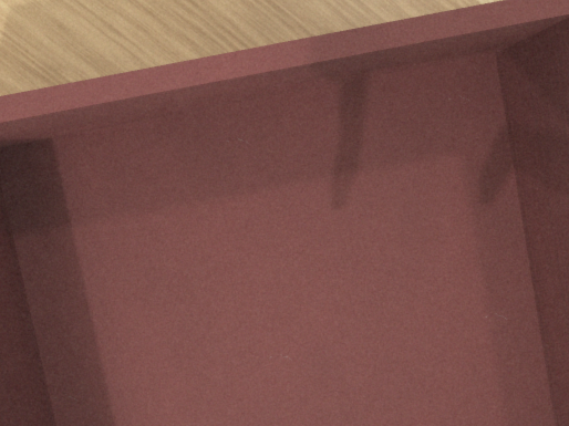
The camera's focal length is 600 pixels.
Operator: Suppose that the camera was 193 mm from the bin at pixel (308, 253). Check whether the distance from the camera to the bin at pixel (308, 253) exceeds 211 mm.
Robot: Nope
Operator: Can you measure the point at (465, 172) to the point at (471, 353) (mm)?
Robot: 59 mm
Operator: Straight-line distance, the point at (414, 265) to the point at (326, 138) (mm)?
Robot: 49 mm
